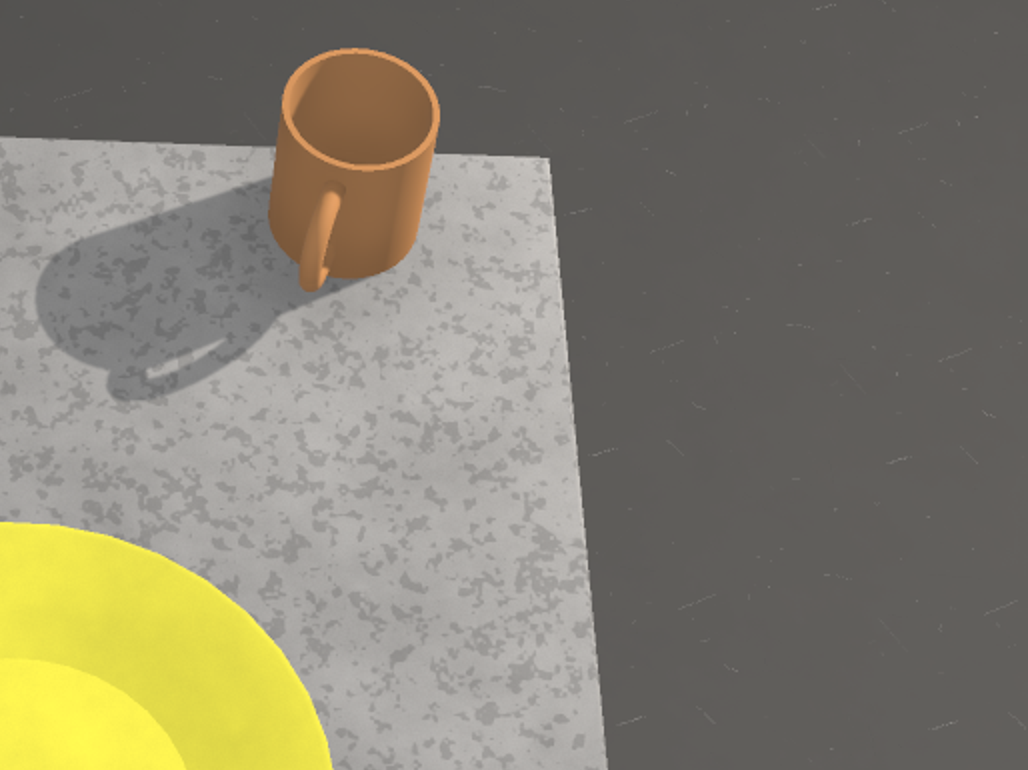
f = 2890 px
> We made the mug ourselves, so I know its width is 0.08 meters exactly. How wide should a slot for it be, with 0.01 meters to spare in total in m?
0.09 meters
